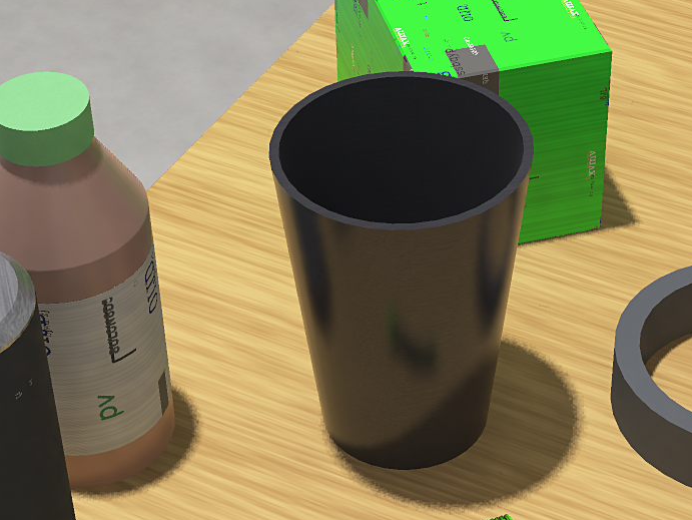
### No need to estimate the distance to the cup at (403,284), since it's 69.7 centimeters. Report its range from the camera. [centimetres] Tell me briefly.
The distance between the lens and the cup at (403,284) is 69.7 centimetres.

